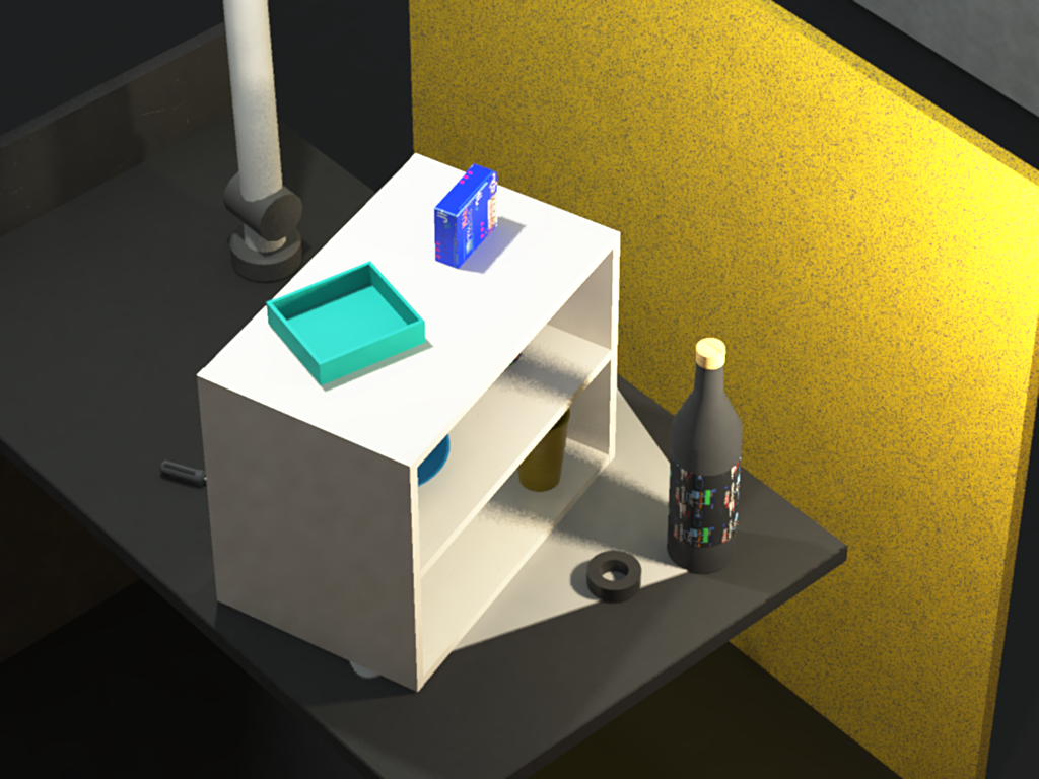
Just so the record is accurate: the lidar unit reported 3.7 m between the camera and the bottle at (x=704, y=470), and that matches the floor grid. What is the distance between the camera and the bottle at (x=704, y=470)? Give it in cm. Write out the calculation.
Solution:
Depth ≈ 370.0 cm (as stated)
Answer: 370.0 cm
